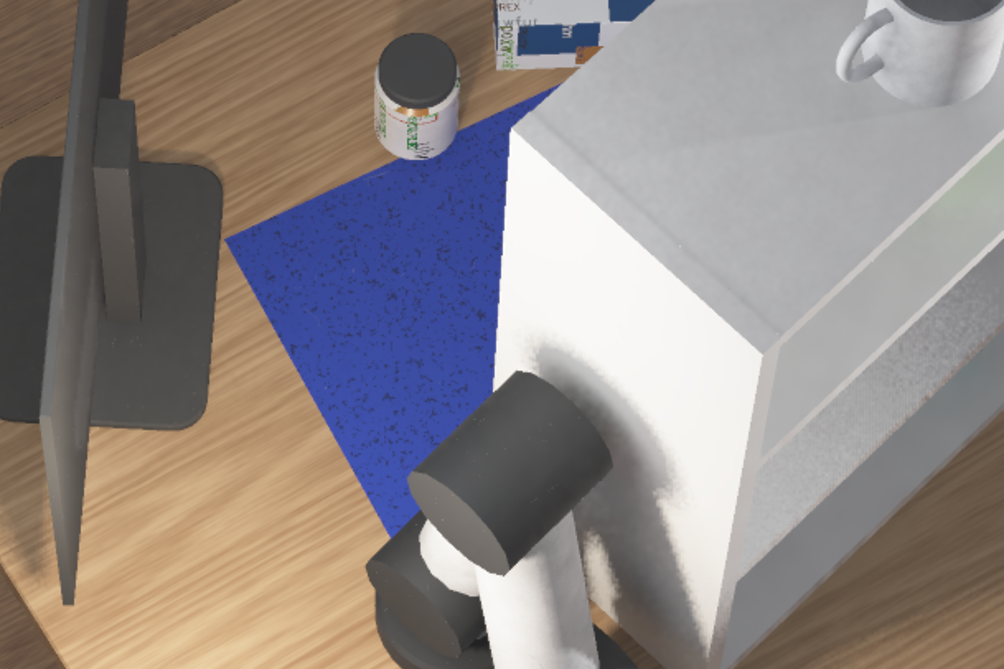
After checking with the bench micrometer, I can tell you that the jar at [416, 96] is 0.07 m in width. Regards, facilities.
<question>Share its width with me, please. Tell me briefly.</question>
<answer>I'll go with the given 0.07 m.</answer>
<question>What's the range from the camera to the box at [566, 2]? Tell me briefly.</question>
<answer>4.51 m from the camera.</answer>
